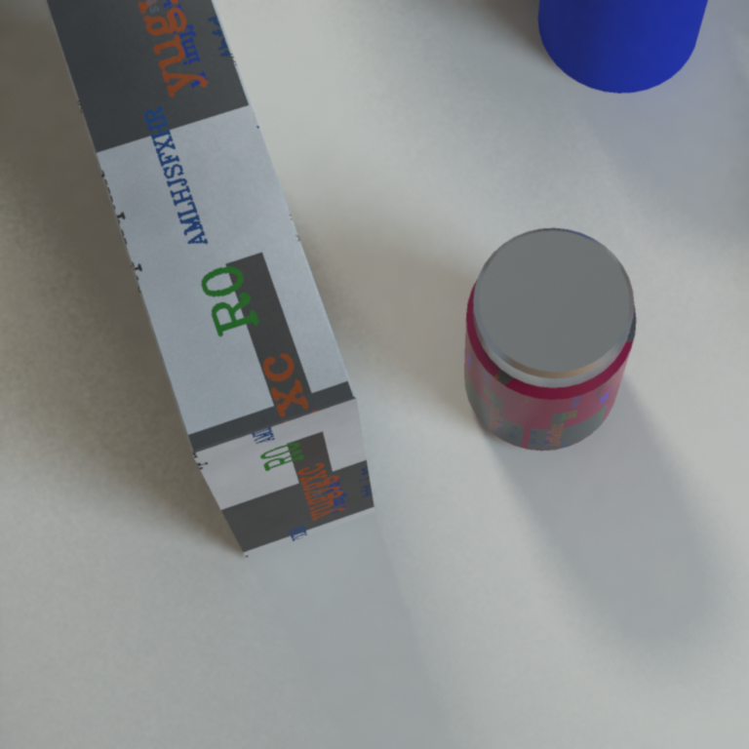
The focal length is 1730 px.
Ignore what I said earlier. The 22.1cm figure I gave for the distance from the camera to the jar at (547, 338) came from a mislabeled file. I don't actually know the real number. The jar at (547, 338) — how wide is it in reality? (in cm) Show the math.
Distance ≈ 66.7 cm
Edges: (466, 334), (632, 344)
Size in the image = √((632 - 466)² + (344 - 334)²) = 166 px
Real size = distance · size in the image / focal length = 66.7 · 166 / 1730 = 6.4 cm
